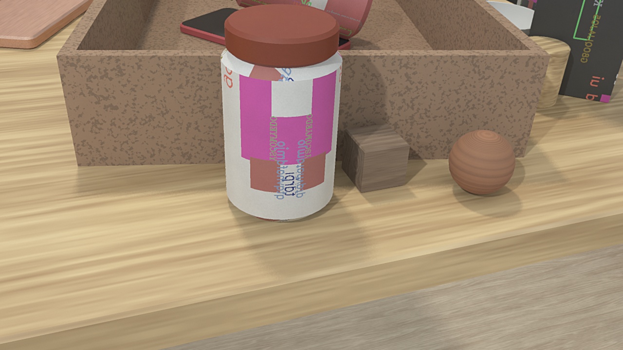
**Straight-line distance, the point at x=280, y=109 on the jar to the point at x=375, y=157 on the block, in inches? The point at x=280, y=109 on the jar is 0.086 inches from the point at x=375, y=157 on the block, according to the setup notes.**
0.086 inches can't be right. It looks like about 3 inches.

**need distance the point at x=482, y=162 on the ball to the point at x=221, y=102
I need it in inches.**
6 inches

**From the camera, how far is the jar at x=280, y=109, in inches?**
12 inches

